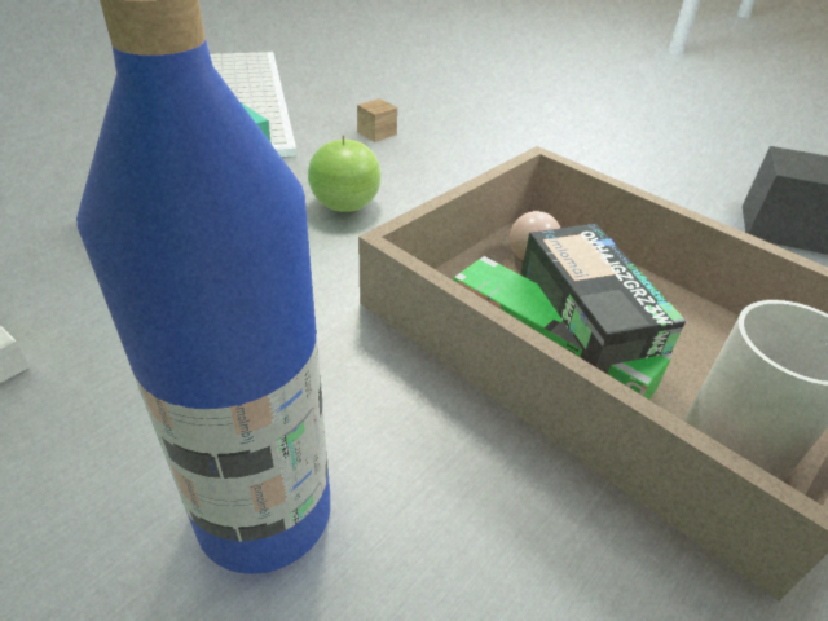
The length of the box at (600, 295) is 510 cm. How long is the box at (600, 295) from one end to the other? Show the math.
510 cm can't be right, so I'll go by the picture.
Distance ≈ 48.2 cm
Edges: (534, 232), (648, 356)
Size in pixels = √((648 − 534)² + (356 − 232)²) = 168 px
Focal length ≈ 600 px
True size = distance × size in pixels / focal length = 48.2 × 168 / 600 = 13.5 cm
